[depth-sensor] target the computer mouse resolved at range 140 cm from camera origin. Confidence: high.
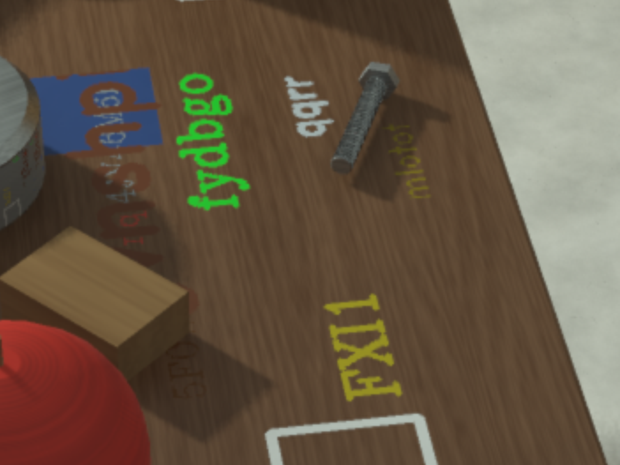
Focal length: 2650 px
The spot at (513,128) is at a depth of 212 cm.
